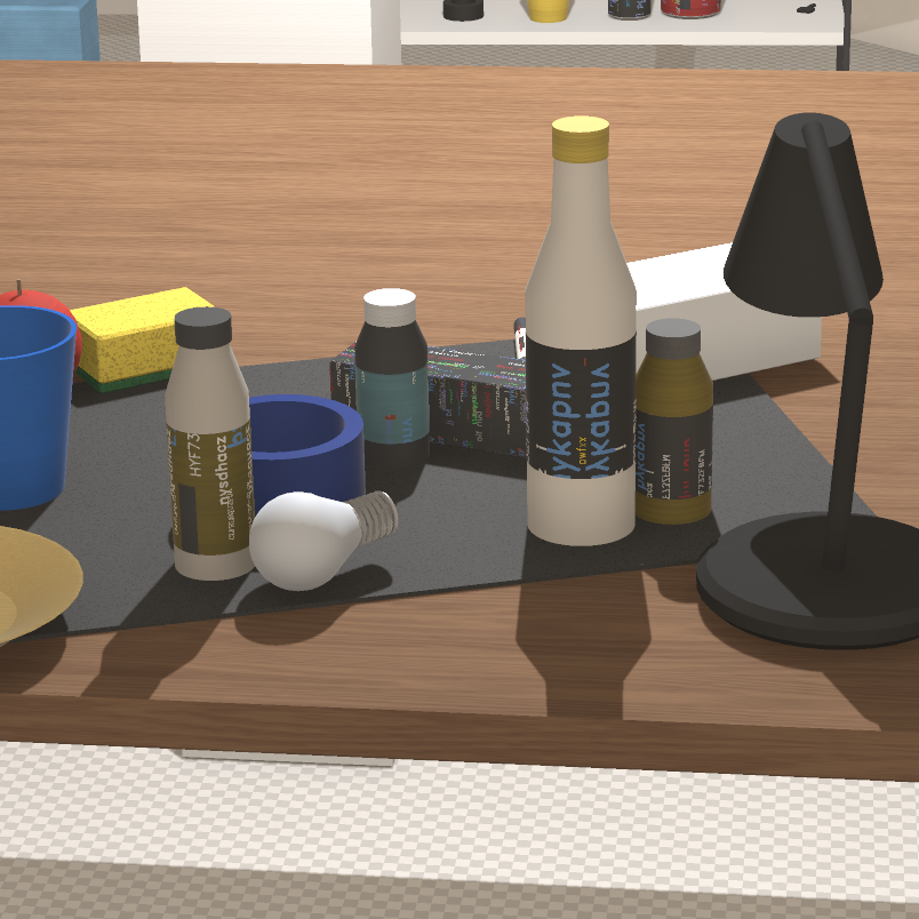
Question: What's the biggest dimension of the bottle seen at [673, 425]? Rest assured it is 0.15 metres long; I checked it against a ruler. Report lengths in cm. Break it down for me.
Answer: True span ~ 15.0 cm (as stated)
So the length is 15.0 cm.
